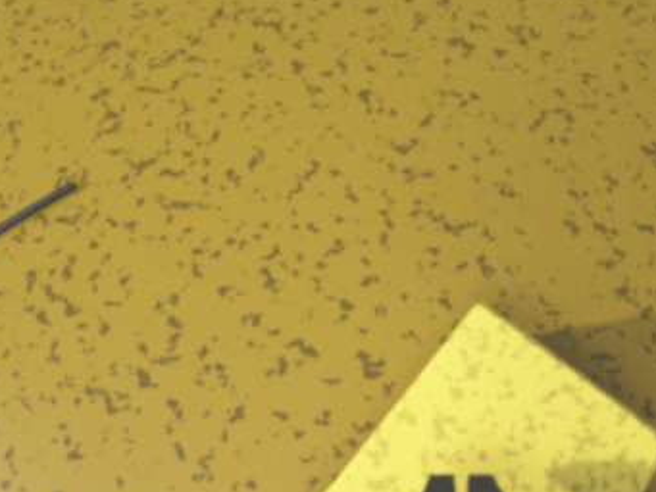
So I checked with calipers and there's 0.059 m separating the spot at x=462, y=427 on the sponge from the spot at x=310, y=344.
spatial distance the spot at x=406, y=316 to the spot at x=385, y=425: 0.052 m
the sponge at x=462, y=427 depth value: 0.136 m
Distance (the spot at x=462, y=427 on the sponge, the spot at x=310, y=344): 0.059 m
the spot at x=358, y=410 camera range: 0.174 m
